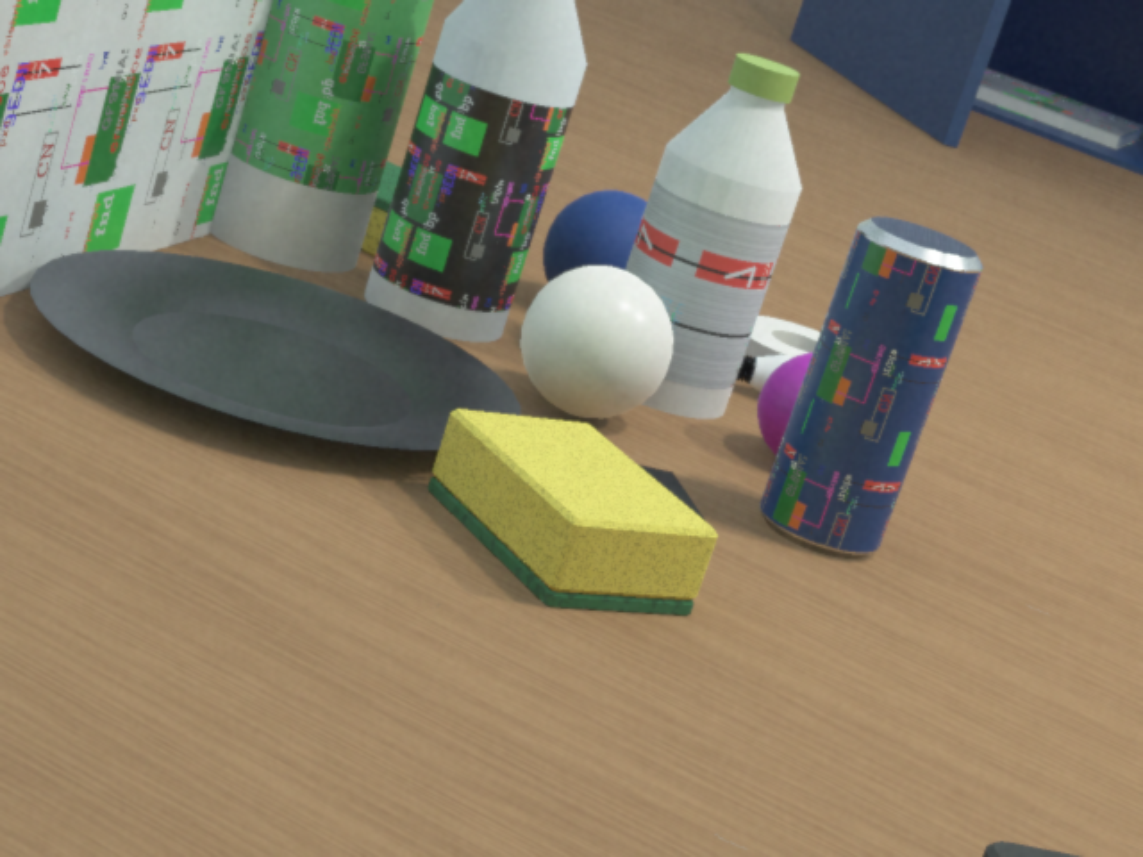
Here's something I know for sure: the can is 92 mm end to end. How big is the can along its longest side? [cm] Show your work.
Actual size ~ 9.2 cm (as stated)
No estimate is needed, so the answer is 9.2 cm.
